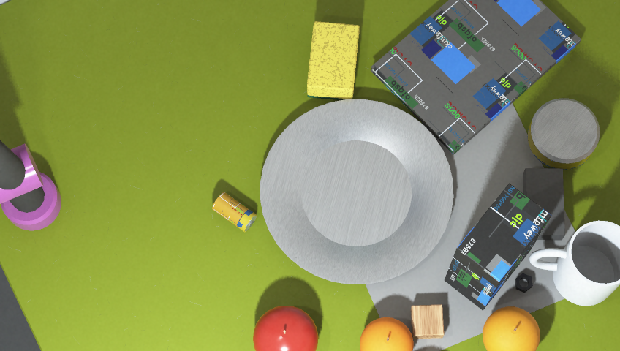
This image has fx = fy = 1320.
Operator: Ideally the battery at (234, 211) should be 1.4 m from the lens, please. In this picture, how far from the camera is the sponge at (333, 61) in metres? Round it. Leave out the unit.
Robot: 1.7
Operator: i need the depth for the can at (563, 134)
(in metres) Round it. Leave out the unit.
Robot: 1.6
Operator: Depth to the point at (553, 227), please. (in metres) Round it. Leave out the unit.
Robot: 1.6
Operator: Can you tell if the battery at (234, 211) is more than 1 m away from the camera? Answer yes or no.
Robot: Yes.
